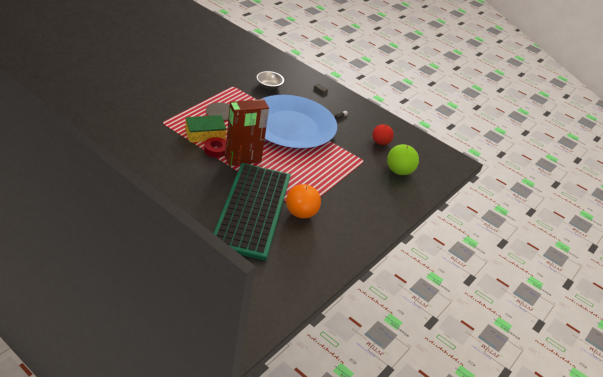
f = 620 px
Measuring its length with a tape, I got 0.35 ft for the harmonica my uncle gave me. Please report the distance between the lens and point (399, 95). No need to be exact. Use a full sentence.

The camera depth at point (399, 95) is 12 ft.

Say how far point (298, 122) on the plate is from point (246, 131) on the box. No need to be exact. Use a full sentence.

The Euclidean distance from point (298, 122) on the plate to point (246, 131) on the box measures 1 ft.

